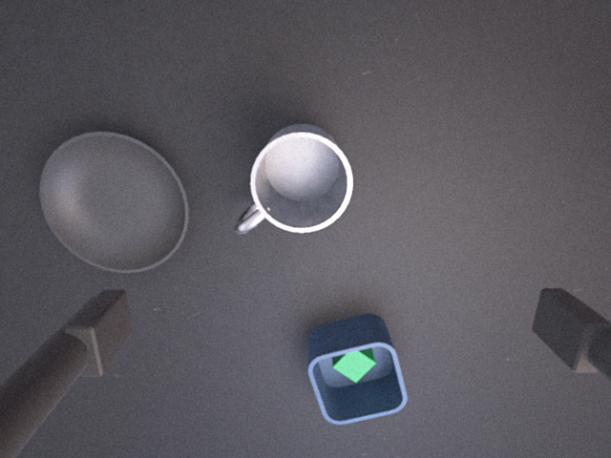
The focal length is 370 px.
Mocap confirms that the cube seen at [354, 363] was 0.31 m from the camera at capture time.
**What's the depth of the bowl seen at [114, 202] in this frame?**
0.288 m

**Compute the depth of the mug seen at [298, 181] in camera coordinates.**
0.283 m

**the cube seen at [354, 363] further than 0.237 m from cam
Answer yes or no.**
yes

